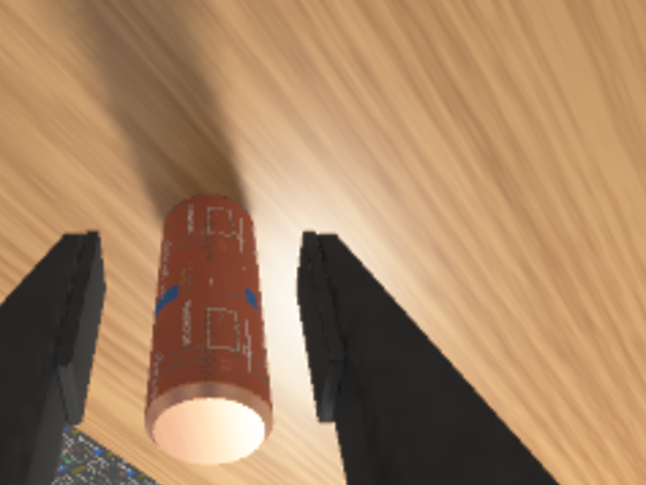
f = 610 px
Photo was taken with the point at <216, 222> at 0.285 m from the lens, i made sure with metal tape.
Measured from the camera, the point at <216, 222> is 0.285 m away.
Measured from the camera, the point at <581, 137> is 0.319 m away.
